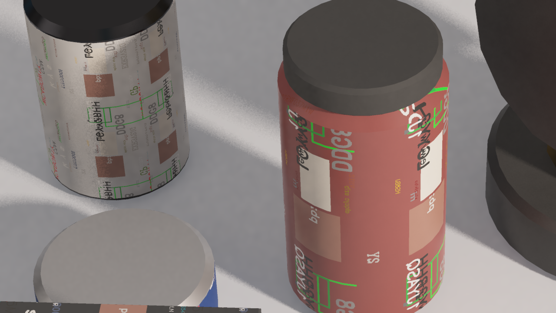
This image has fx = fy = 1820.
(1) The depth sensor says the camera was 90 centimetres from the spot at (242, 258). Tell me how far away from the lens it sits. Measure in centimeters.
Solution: 90 centimetres.
